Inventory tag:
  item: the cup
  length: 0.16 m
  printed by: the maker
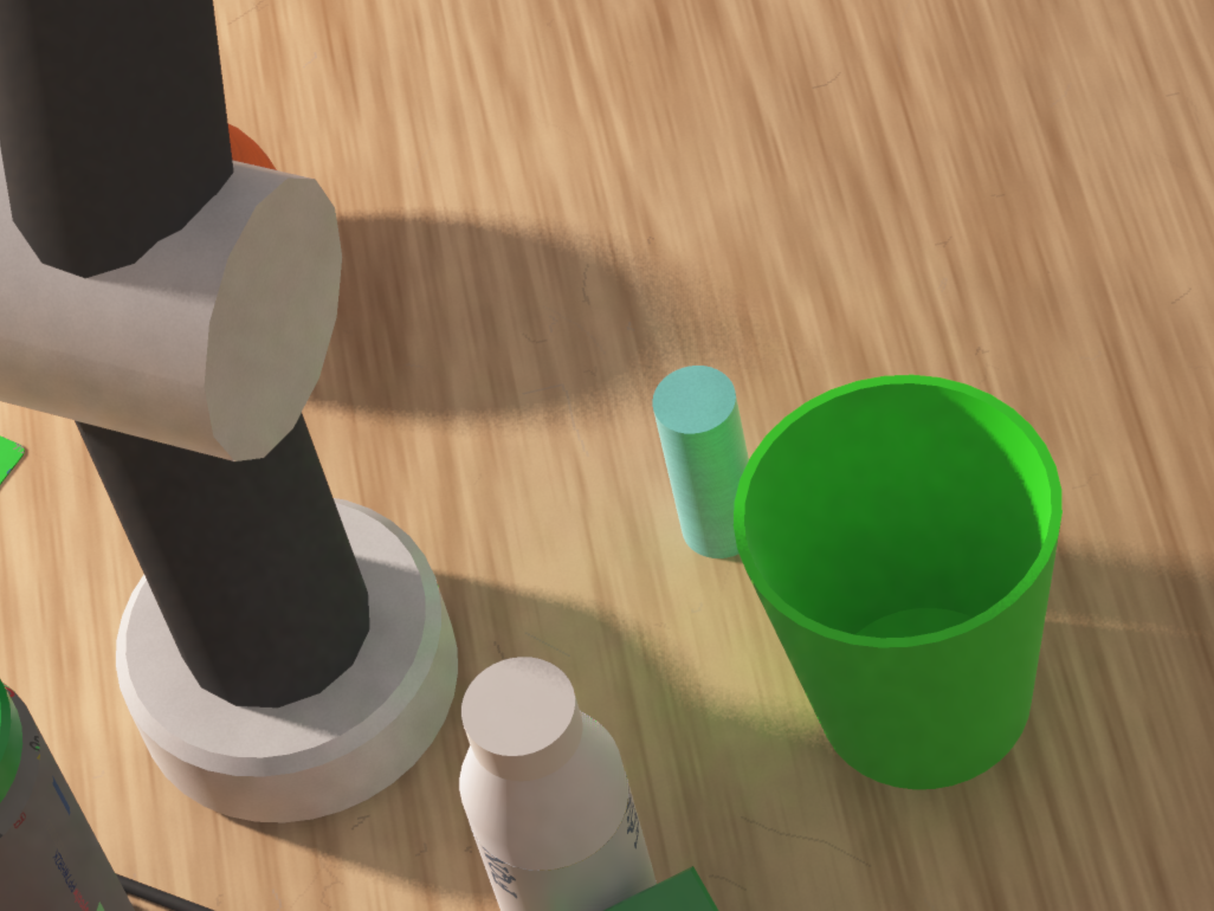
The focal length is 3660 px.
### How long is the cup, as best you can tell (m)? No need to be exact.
0.16 m

